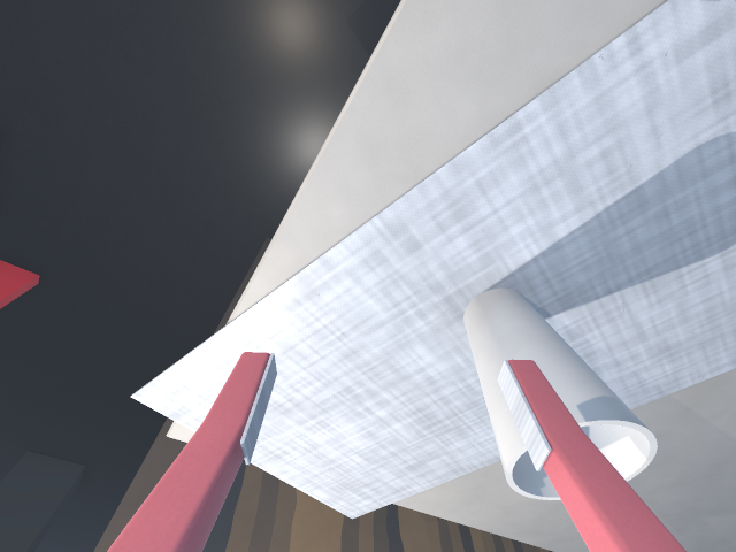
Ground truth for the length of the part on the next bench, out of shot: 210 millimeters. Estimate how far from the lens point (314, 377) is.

About 279 millimeters.

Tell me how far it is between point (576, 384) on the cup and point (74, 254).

About 1519 millimeters.

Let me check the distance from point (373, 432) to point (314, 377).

About 94 millimeters.

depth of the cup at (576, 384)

About 153 millimeters.

